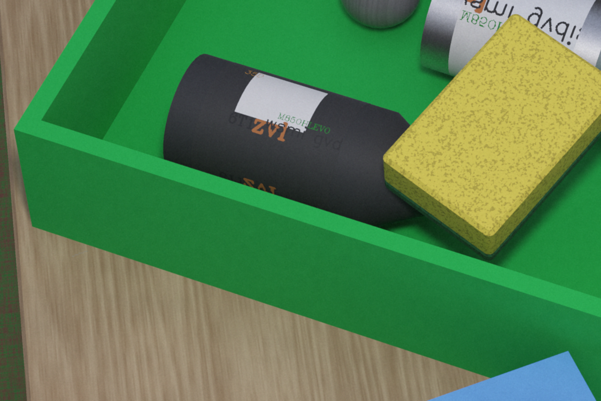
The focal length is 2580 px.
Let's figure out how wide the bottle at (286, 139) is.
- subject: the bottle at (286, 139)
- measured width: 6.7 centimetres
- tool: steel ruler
6.7 centimetres.

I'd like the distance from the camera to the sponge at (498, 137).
About 143.9 centimetres.

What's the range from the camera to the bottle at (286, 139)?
About 148 centimetres.

